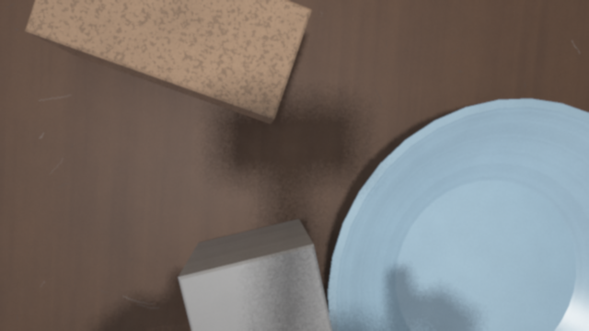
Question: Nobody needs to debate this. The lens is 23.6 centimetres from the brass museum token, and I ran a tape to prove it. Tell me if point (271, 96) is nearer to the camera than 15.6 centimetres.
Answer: yep

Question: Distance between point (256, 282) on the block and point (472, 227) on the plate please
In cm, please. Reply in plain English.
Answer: ~10 centimetres

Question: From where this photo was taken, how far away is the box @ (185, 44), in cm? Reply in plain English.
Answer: Around 12.2 centimetres.

